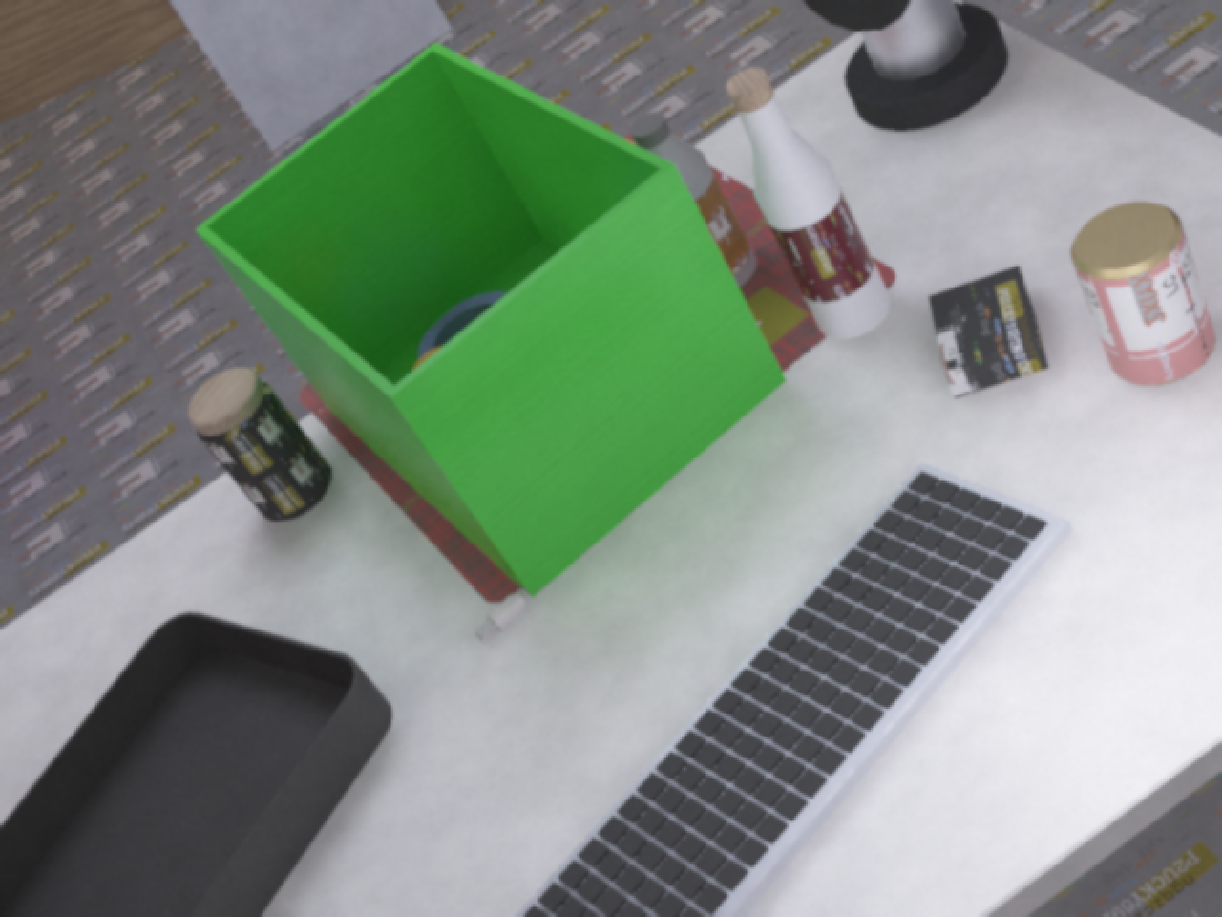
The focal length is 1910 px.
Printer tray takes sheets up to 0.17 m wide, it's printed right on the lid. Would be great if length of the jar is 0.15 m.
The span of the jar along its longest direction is 0.14 m.
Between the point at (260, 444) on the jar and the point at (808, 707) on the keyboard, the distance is 0.57 m.
